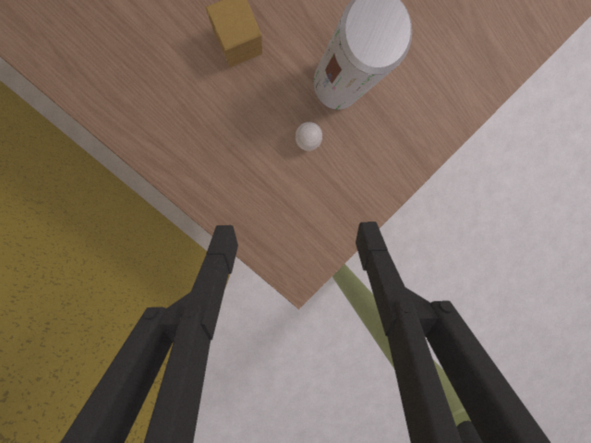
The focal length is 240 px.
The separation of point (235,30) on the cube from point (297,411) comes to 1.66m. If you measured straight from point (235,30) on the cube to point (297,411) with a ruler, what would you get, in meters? 1.66m
